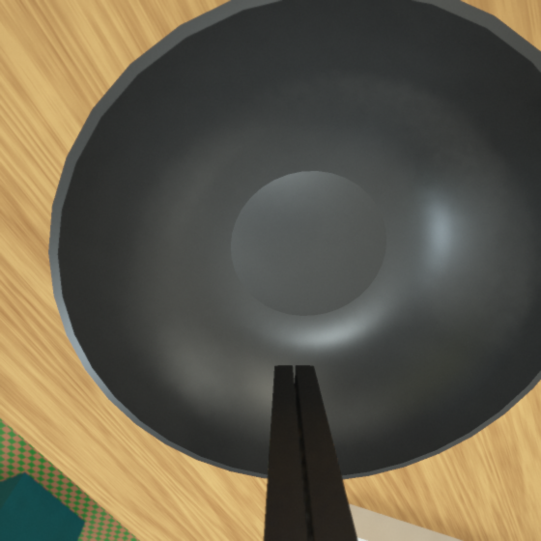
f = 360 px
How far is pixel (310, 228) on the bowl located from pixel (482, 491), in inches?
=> 9.8
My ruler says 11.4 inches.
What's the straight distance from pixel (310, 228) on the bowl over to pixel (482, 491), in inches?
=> 11.4
